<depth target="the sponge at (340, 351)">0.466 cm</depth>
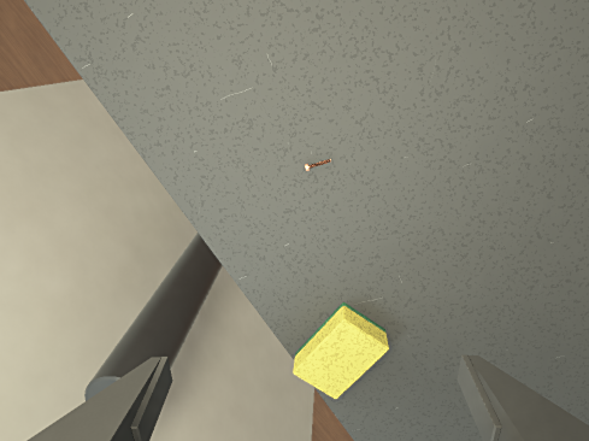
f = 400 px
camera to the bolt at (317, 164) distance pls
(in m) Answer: about 0.405m
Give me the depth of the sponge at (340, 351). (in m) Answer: That 0.466 cm doesn't fit this picture. I'd estimate 0.466m.
